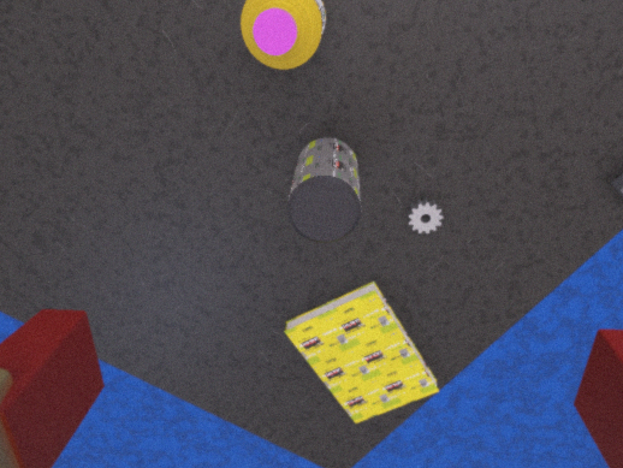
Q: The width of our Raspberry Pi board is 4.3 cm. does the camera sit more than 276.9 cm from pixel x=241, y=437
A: No
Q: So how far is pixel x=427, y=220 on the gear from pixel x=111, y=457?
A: ~196.7 cm
